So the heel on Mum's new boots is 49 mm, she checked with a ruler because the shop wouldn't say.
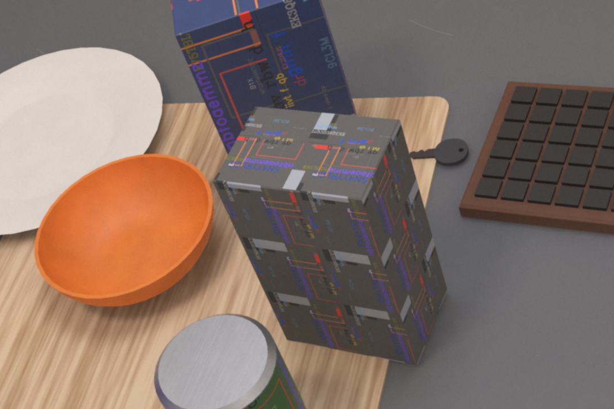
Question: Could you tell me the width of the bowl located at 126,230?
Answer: I'd say 139 mm.

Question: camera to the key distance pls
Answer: Approximately 866 mm.

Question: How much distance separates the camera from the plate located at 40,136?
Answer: It's about 1017 mm away.

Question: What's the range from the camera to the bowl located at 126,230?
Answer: Maybe 908 mm.

